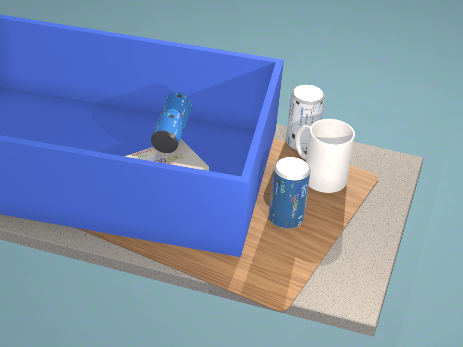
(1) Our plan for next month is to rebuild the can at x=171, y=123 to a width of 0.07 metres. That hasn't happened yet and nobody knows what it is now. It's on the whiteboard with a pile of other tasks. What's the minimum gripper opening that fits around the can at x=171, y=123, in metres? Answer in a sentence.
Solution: I'd put it at 0.05 metres.
